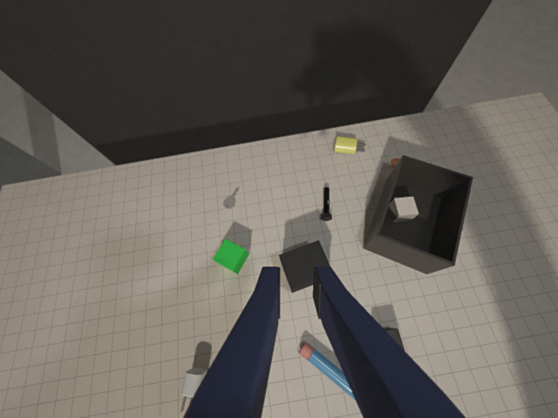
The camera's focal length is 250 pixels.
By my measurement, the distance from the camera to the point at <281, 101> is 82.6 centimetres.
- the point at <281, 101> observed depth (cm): 82.6
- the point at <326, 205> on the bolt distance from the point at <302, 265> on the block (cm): 13.9
